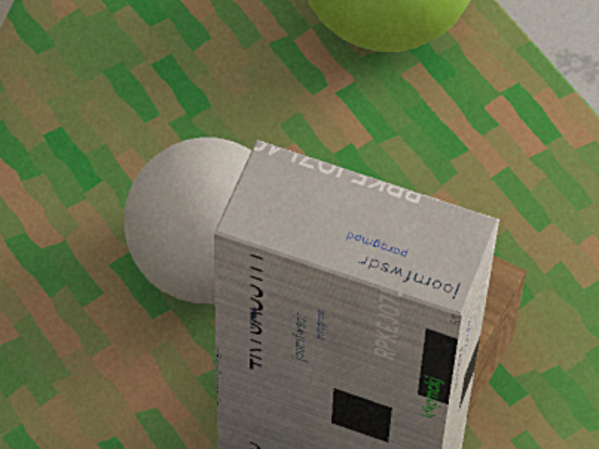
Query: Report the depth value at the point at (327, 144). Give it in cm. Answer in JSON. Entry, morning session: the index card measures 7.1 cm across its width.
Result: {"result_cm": 110.1}
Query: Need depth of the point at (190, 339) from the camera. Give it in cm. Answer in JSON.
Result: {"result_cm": 105.2}
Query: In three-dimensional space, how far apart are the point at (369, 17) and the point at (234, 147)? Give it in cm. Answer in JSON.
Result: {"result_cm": 9.3}
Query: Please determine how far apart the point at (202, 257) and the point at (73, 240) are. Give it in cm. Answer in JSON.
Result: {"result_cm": 8.4}
